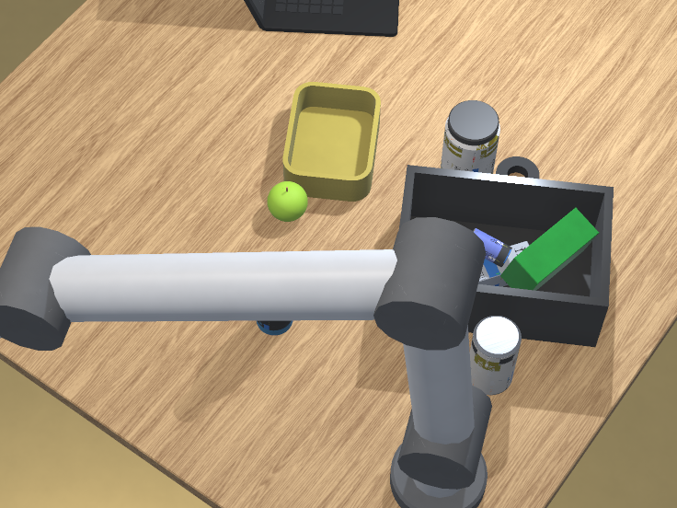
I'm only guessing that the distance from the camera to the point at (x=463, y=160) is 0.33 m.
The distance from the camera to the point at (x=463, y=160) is 2.28 m.
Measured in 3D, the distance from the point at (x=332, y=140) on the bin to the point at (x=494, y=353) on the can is 0.5 m.
